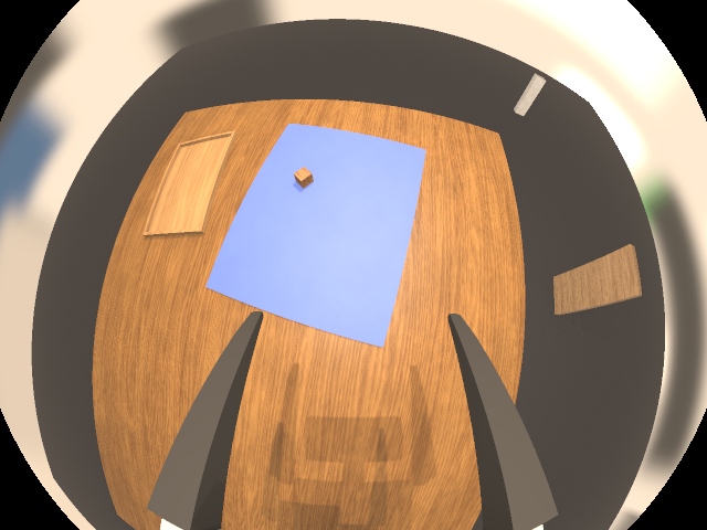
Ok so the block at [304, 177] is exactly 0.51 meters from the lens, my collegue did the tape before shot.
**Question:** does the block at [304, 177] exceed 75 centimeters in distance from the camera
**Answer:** Nope.

